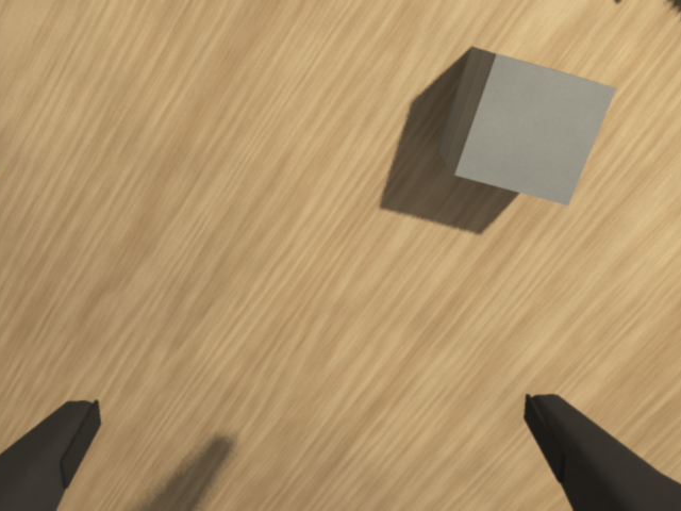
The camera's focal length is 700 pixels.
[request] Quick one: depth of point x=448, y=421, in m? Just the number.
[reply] 0.292
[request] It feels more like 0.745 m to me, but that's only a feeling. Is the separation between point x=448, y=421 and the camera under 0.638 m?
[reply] Yes
